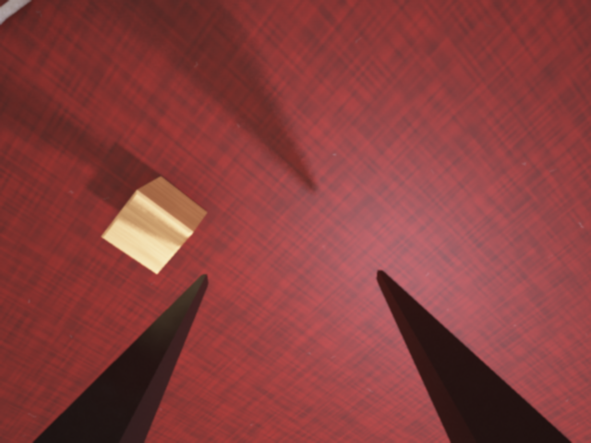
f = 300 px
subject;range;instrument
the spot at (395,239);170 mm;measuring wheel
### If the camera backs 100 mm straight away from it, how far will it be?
270 mm

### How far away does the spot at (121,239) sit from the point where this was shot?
133 mm

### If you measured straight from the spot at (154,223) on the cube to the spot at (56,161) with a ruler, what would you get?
66 mm

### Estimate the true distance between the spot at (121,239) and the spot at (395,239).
139 mm

